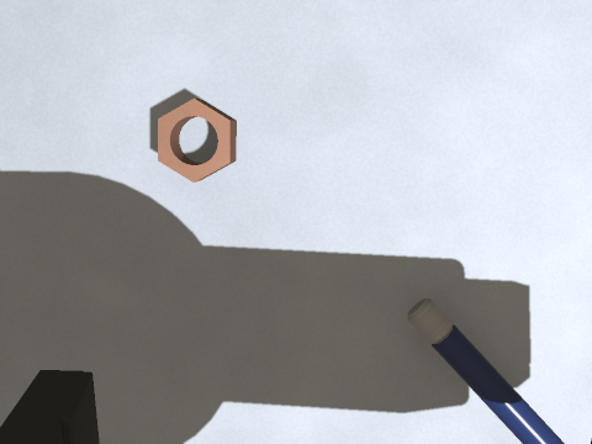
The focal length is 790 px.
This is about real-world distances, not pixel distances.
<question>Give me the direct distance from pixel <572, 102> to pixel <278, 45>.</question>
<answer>roughly 80 millimetres</answer>
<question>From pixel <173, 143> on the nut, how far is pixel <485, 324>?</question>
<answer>roughly 99 millimetres</answer>
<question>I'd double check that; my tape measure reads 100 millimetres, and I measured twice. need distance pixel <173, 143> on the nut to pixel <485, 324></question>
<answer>100 millimetres</answer>
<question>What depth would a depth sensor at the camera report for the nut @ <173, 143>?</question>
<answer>roughly 214 millimetres</answer>
